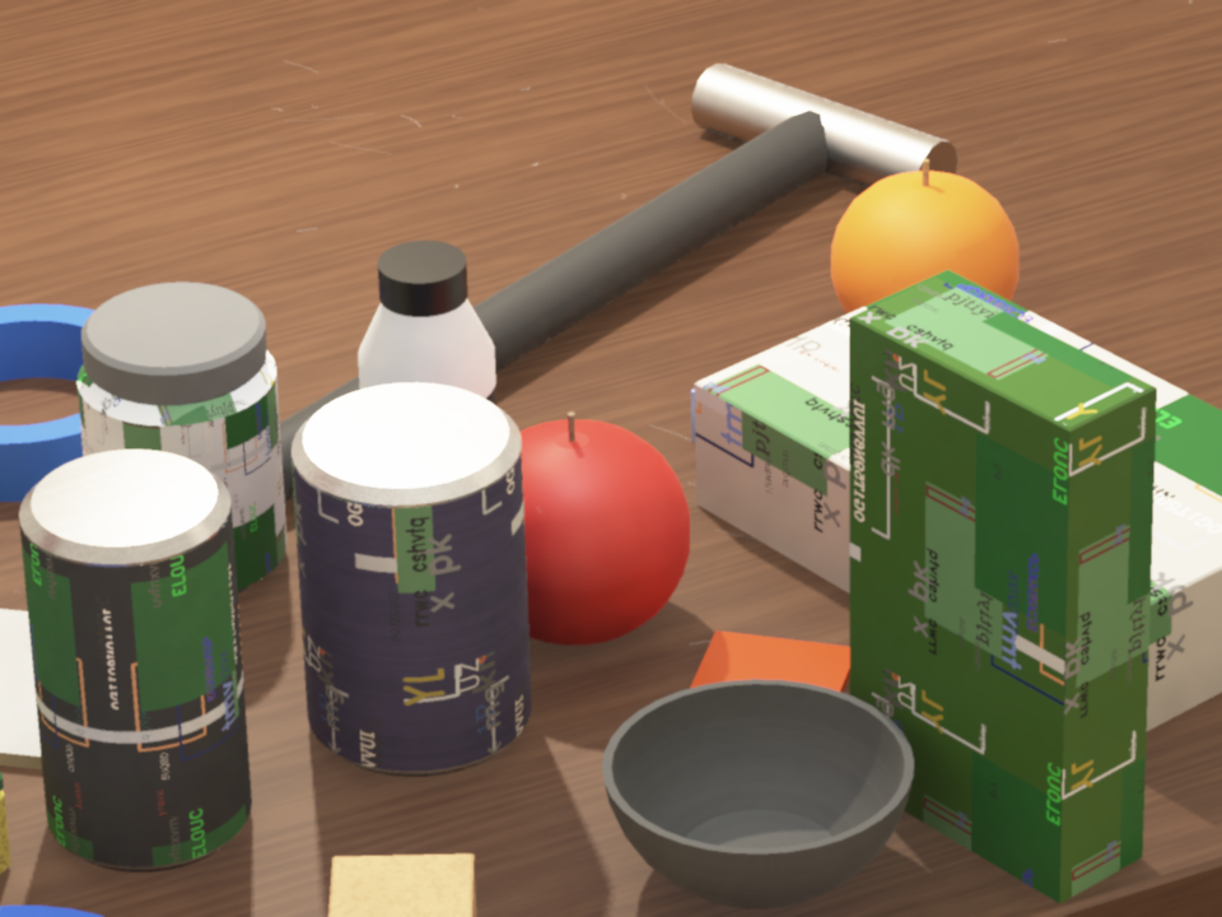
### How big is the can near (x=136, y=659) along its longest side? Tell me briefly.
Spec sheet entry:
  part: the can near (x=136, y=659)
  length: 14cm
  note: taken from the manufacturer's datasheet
It's 14cm long.

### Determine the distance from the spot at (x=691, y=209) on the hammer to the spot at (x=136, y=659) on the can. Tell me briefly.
46cm

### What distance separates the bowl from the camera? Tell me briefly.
185cm from the camera.

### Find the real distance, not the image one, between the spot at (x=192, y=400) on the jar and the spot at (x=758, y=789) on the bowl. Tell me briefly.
Straight line: 25cm.

